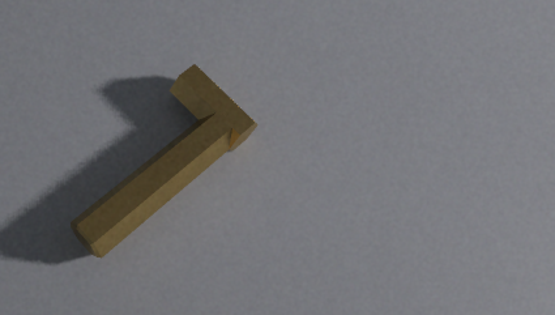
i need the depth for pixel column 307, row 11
0.132 m, roughly.
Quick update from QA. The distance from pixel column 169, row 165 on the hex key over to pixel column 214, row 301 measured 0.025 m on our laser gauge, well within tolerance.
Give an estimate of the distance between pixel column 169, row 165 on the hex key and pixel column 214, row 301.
I get 0.025 m.
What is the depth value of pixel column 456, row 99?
It's 0.133 m away.
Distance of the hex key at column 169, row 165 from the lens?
0.101 m from the camera.
